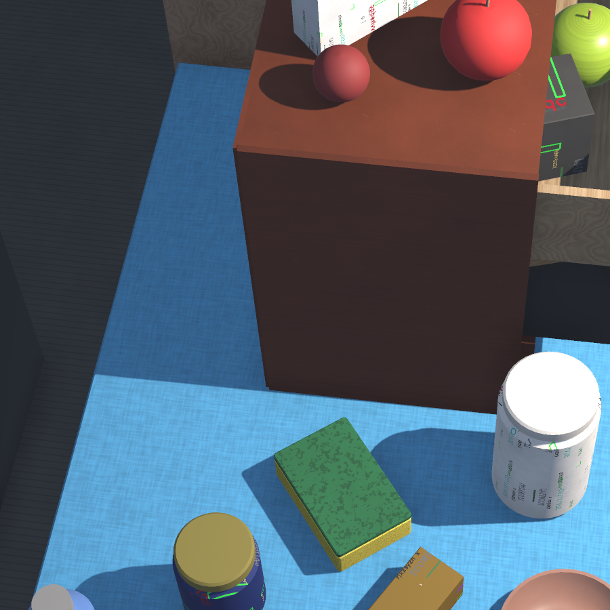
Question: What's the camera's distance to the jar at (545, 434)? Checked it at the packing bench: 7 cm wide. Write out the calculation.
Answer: Physical size ≈ 7.0 cm (from the question)
Opposite edges: (495, 430), (595, 439)
Size in pixels = √((595 - 495)² + (439 - 430)²) = 100 px
Focal length ≈ 1710 px
Distance = focal length · physical size / size in pixels = 1710 · 7.0 / 100 = 119.7 cm
